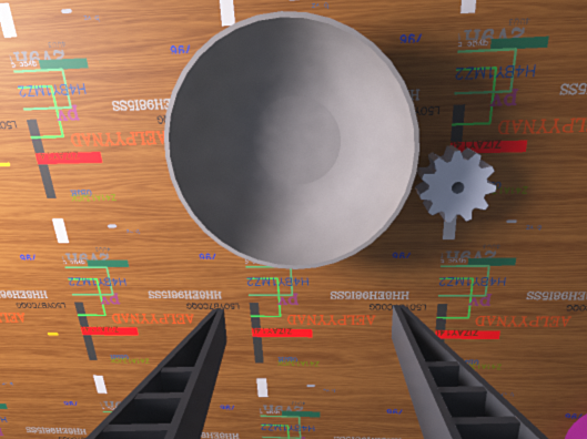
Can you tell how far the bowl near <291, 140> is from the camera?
Roughly 12.7 inches.
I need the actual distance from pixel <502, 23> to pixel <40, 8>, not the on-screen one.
They're about 12.6 inches apart.
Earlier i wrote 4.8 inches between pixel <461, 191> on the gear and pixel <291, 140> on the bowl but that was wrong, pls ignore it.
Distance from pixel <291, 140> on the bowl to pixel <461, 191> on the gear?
I get 5.1 inches.
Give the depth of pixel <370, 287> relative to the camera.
Close to 14.2 inches.
